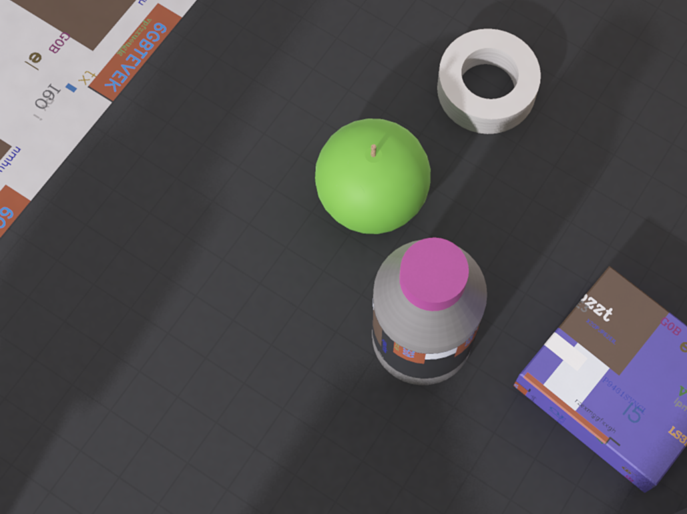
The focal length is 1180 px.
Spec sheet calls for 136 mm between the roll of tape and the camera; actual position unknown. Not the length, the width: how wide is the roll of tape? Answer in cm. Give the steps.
Depth ≈ 65.4 cm
Edges: (439, 69), (536, 93)
Size in pixels = √((536 − 439)² + (93 − 69)²) = 100 px
Real size = depth × size in pixels ÷ focal length = 65.4 × 100 ÷ 1180 = 5.5 cm
